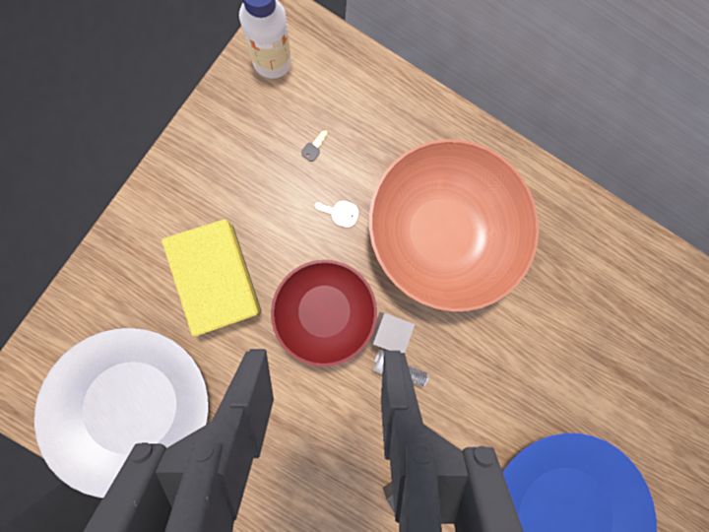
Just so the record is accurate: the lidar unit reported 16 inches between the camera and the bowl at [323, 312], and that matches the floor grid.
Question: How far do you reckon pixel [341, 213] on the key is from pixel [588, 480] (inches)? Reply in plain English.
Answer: The direct distance between pixel [341, 213] on the key and pixel [588, 480] works out to 16.7 inches.

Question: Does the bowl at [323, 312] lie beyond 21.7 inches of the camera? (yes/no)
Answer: no

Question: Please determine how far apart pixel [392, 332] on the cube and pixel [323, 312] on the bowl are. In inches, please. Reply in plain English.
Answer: In the real scene, pixel [392, 332] on the cube and pixel [323, 312] on the bowl are separated by 3.2 inches, point to point.

